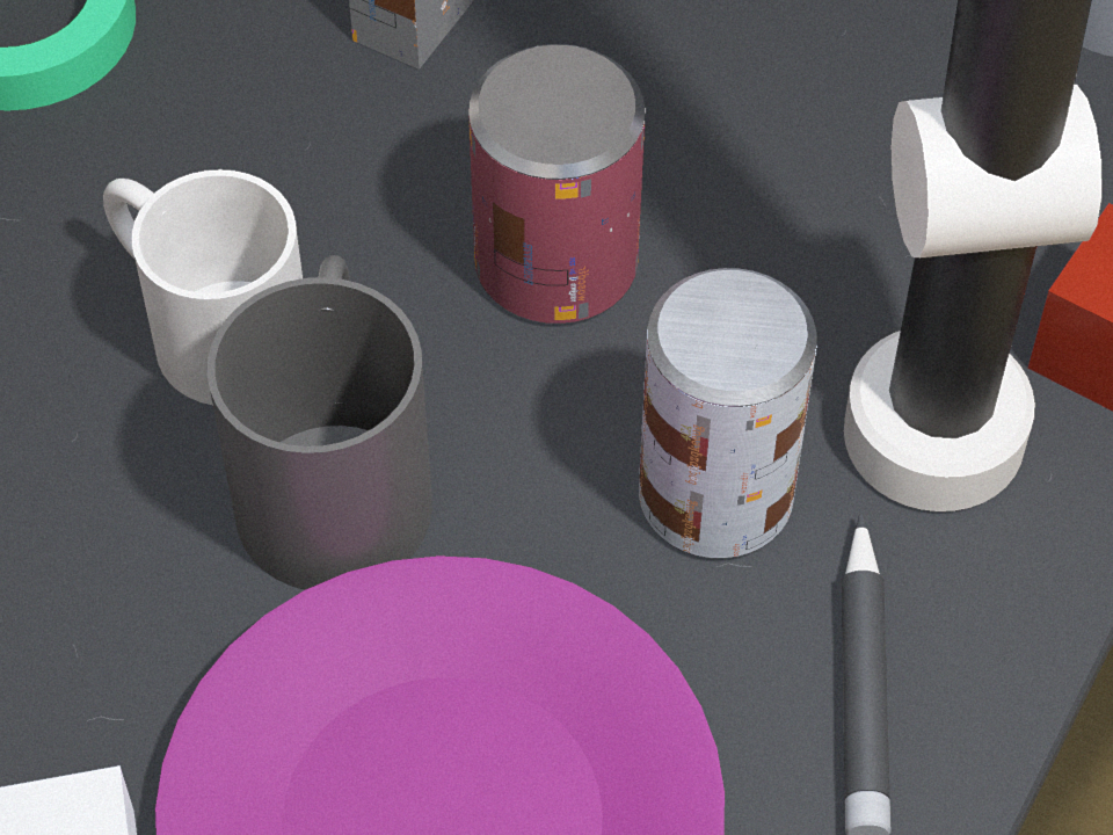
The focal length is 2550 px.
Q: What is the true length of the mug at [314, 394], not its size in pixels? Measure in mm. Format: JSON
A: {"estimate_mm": 122}
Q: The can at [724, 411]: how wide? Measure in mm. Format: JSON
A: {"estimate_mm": 64}
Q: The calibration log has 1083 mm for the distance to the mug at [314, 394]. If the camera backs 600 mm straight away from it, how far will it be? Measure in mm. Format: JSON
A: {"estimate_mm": 1683}
